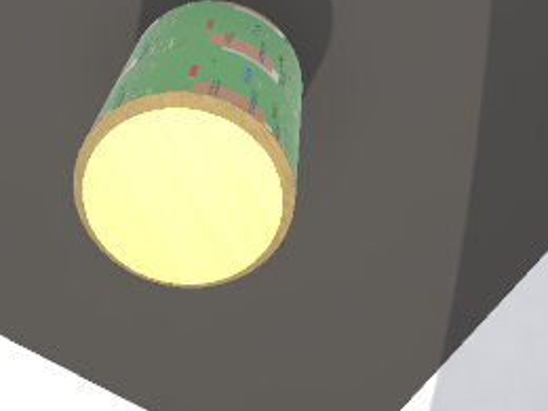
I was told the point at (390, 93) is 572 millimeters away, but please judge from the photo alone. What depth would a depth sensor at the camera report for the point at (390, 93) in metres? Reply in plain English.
That's 0.414 m.
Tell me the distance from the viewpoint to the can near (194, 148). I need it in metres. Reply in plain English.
Approximately 0.31 m.
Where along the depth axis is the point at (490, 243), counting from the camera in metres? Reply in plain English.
About 0.448 m.
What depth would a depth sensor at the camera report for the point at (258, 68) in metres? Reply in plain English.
Around 0.345 m.
